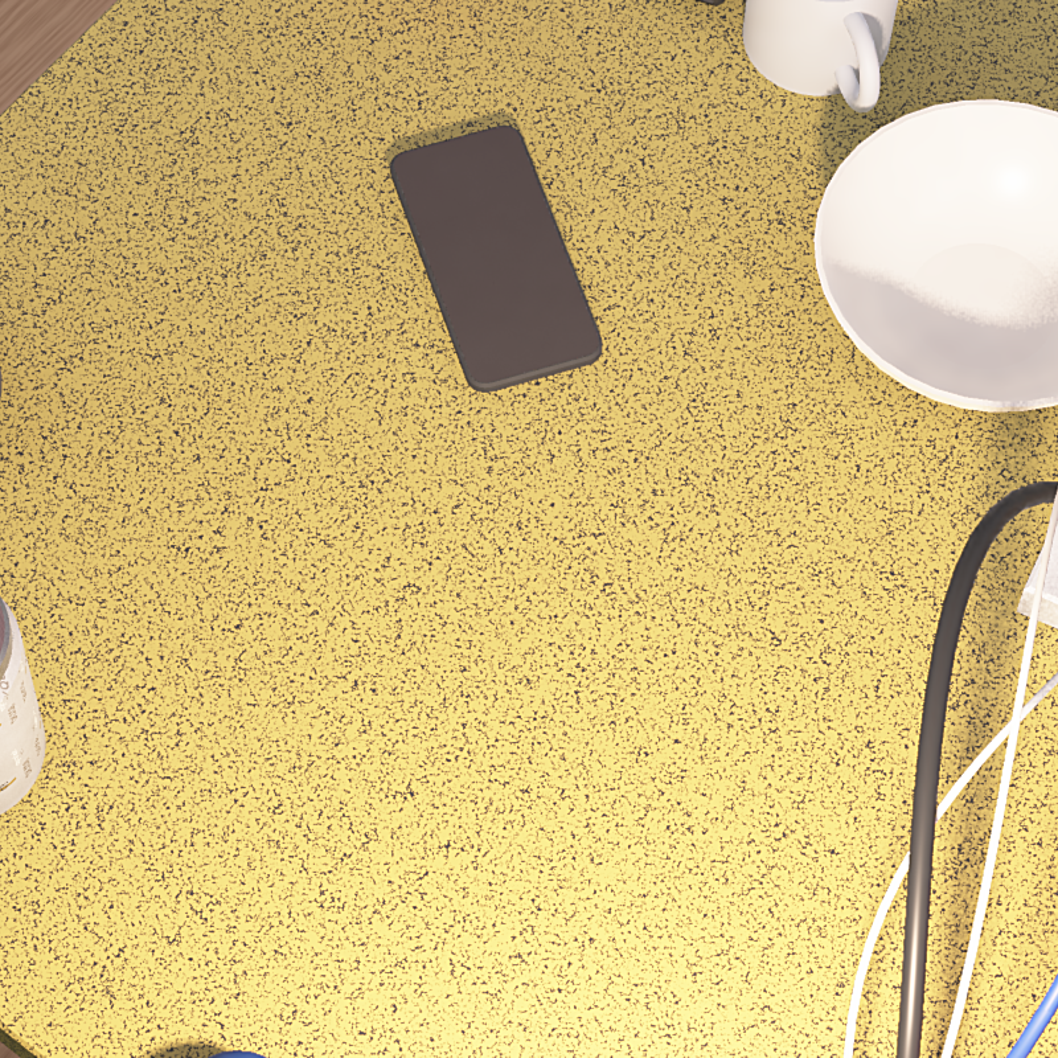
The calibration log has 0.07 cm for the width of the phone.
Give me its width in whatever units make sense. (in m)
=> About 0.07 metres, going by the photo. Is 0.07 cm a typo?
